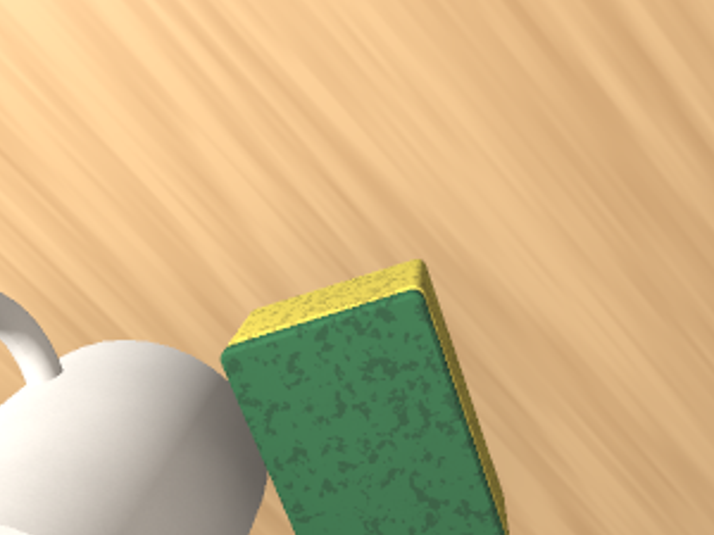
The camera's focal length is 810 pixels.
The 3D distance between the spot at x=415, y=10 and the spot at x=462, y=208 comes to 6 cm.
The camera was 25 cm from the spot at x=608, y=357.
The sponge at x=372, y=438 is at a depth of 22 cm.
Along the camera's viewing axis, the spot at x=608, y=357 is 25 cm out.
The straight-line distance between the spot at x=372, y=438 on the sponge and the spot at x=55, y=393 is 9 cm.
